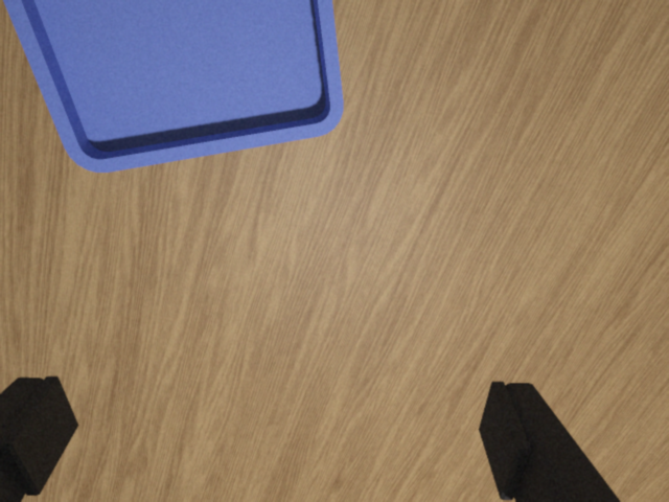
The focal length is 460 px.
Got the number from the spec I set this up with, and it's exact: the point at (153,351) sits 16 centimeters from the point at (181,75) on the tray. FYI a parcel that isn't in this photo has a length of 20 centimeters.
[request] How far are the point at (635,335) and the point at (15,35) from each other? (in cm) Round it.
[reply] 42 centimeters
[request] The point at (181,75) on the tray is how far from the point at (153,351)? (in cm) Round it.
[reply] 16 centimeters
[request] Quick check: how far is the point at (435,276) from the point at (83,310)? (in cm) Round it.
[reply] 21 centimeters
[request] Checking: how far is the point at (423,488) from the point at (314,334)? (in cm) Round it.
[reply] 20 centimeters
